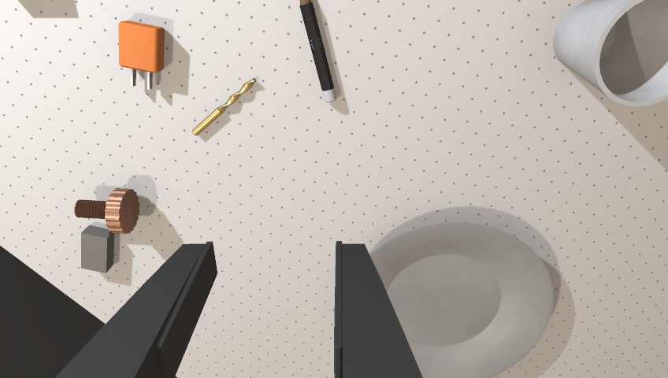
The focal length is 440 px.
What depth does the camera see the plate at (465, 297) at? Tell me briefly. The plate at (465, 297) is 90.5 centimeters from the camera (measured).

The stated value is 90.5 centimeters.

